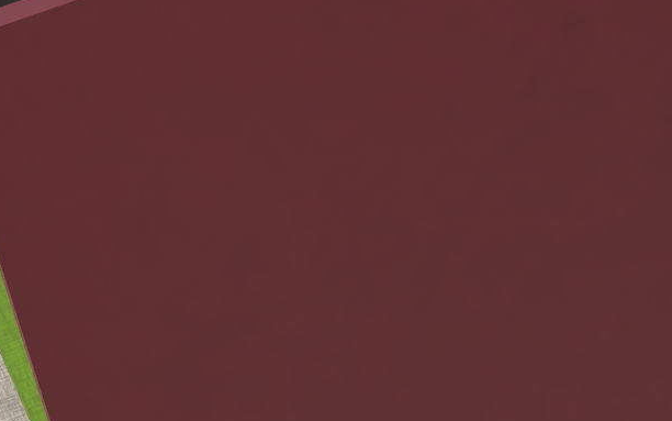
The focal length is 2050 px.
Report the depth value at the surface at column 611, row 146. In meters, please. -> About 1.43m.
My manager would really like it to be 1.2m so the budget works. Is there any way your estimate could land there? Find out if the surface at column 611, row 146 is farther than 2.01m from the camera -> No.
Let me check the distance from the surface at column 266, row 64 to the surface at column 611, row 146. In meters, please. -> About 0.29m.
